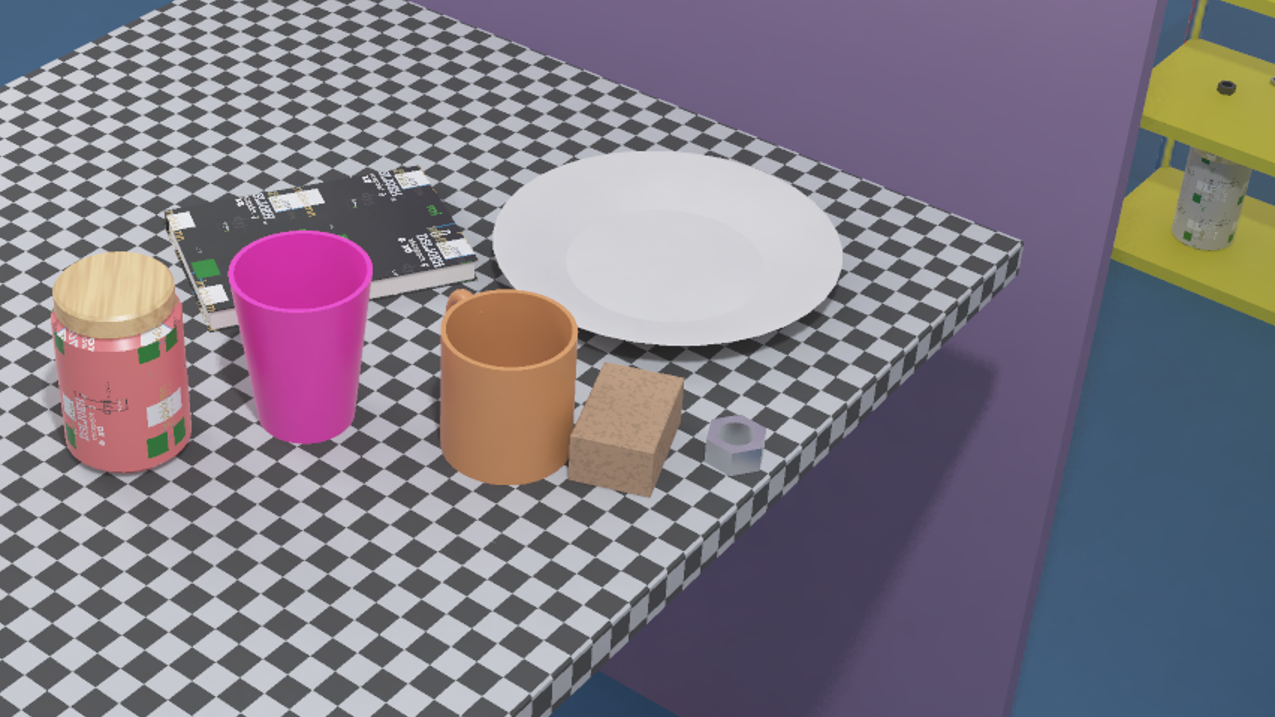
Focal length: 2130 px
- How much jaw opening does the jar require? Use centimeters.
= 7
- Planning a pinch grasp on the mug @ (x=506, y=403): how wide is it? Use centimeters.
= 7.5
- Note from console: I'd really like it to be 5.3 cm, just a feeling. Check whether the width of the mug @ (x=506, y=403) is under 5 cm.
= No.
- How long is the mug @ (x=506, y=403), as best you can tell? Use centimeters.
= 11.3
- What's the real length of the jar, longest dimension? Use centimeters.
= 12.5
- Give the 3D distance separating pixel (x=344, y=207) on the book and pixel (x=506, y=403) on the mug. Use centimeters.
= 28.7
